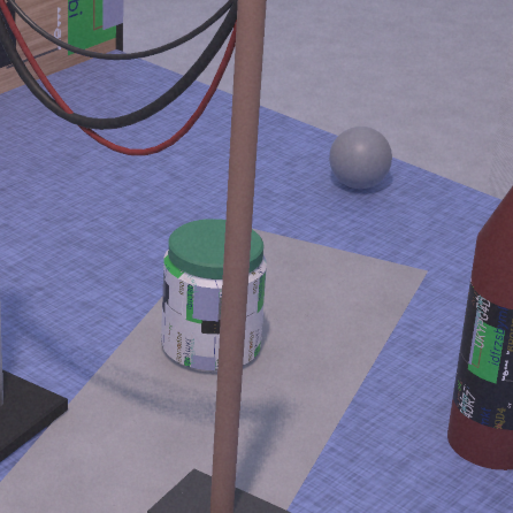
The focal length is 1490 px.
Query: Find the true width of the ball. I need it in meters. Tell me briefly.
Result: 0.06 m, roughly.
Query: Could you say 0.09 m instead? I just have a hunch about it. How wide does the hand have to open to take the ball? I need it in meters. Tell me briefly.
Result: It measures about 0.06 m.
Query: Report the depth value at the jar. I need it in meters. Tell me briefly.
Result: Somewhere near 1.25 m.
